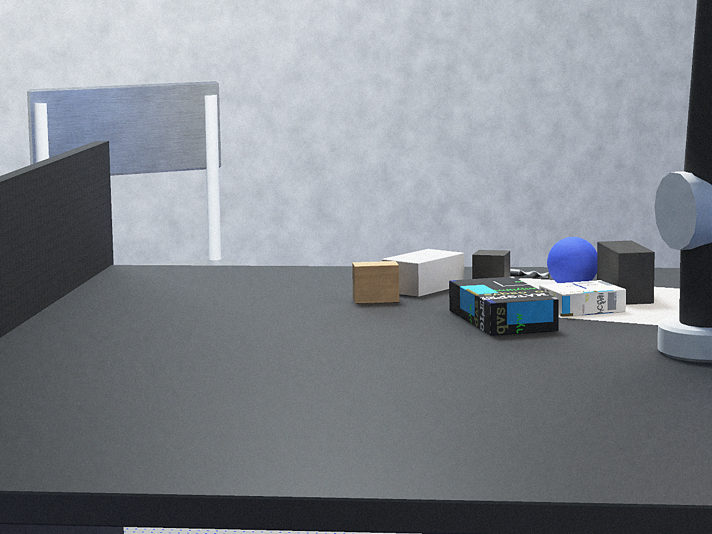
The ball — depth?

approx. 2.34 m

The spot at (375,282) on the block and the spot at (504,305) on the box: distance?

approx. 0.26 m

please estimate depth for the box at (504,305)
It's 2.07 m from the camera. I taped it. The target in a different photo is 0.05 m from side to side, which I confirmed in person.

2.07 m

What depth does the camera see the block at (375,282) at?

approx. 2.28 m

